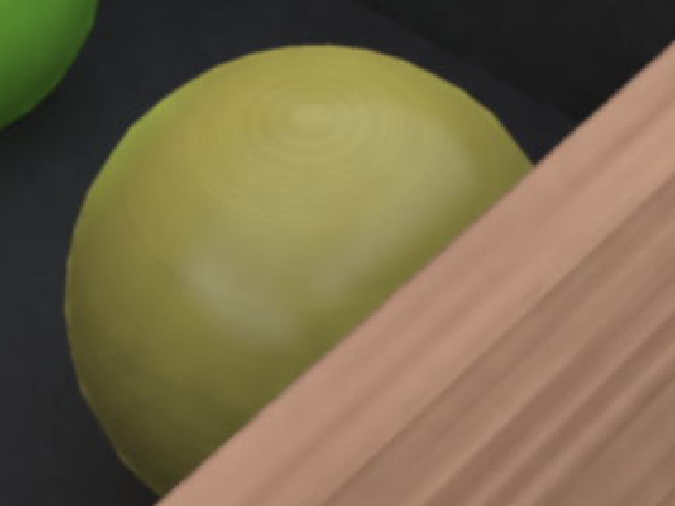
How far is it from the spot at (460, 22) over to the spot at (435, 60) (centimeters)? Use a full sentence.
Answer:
The distance from the spot at (460, 22) to the spot at (435, 60) is 0.9cm.
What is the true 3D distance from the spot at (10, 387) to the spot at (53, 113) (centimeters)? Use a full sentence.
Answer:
The vector from the spot at (10, 387) to the spot at (53, 113) has a length of 5.8cm.
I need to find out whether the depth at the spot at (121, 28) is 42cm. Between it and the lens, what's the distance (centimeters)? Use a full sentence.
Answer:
Seen from the camera, the spot at (121, 28) lies at a depth of 44.8cm.
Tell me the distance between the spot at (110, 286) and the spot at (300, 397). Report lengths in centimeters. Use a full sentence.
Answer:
The segment joining the spot at (110, 286) and the spot at (300, 397) has a length of 8.1cm.
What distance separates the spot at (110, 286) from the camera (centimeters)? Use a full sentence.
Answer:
The distance between the lens and the spot at (110, 286) is 33.9cm.
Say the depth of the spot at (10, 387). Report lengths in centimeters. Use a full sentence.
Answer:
The camera depth at the spot at (10, 387) is 39.5cm.
